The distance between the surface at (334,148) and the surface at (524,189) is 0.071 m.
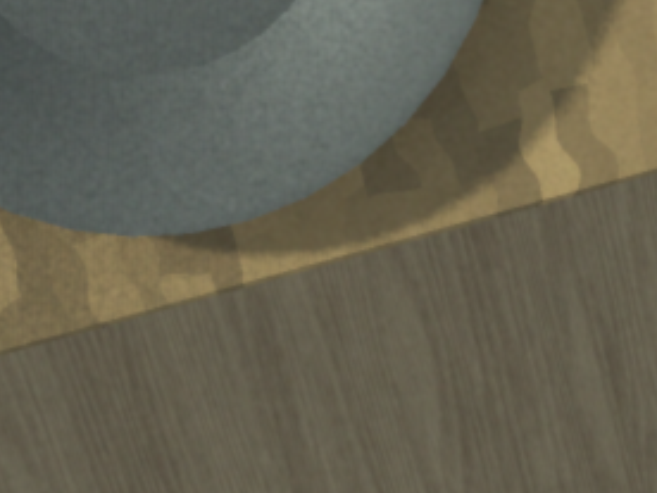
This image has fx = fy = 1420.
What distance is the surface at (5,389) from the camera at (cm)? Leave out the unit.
157
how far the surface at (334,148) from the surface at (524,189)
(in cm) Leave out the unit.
7.1
